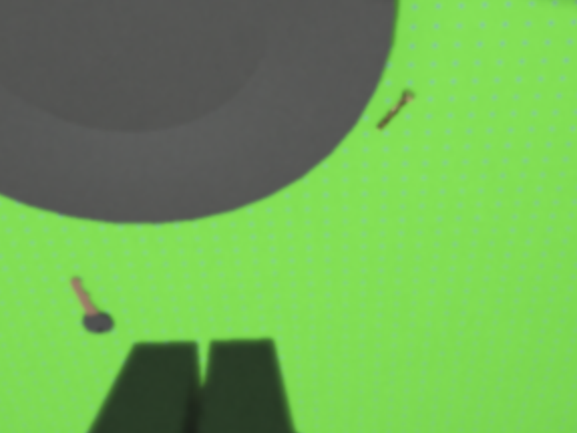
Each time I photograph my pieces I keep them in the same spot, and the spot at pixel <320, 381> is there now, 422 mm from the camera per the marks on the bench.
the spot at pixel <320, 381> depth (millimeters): 422
